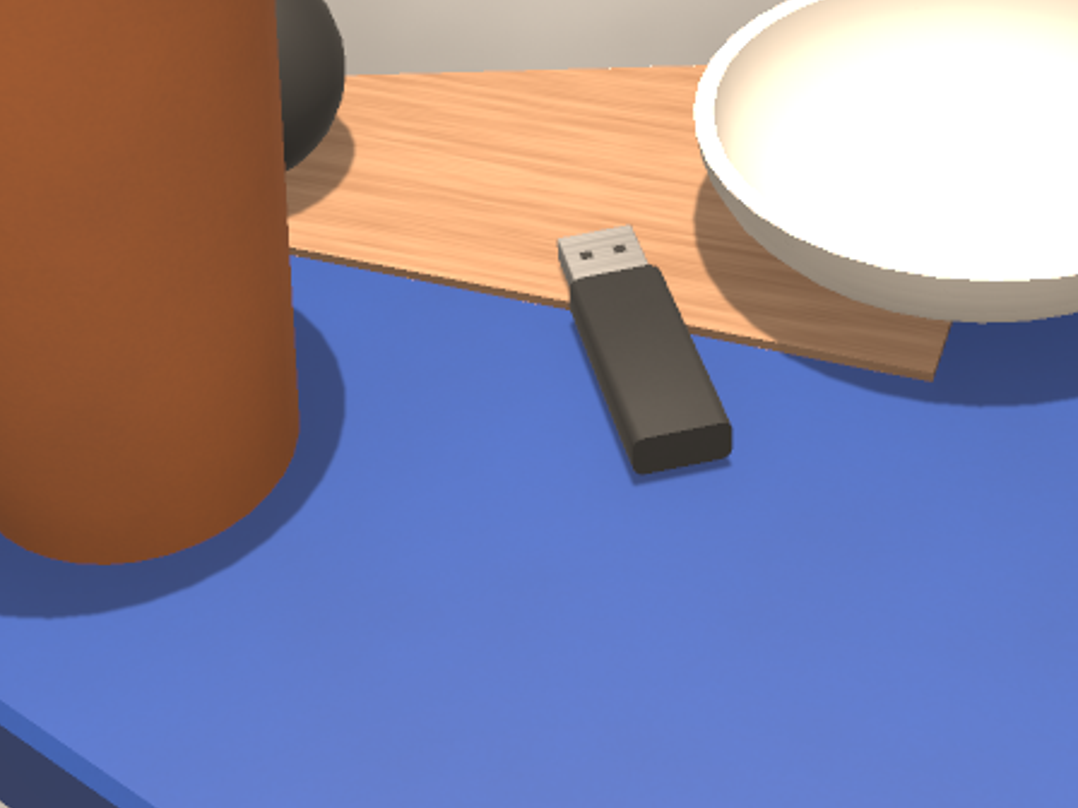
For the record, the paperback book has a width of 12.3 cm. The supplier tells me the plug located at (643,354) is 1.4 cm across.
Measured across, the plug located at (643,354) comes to 1.4 cm.
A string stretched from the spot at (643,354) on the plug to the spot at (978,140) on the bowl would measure 7.1 cm.
